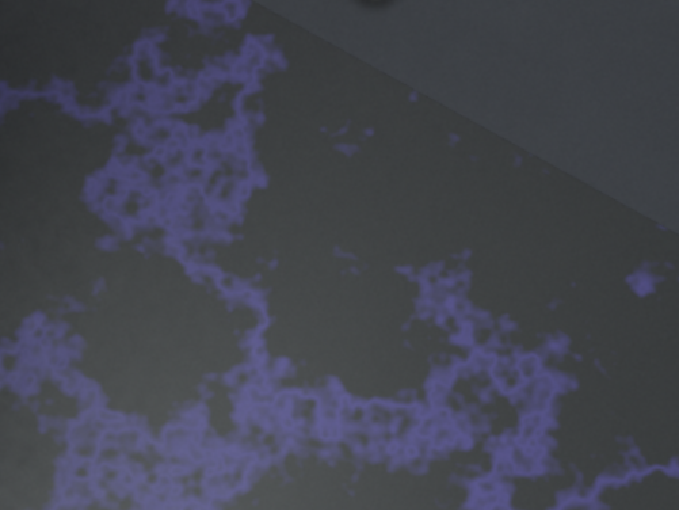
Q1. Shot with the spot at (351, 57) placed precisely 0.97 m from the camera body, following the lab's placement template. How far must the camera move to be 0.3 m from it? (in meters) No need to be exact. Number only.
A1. 0.67

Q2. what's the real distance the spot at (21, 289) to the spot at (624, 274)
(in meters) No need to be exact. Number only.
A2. 0.26

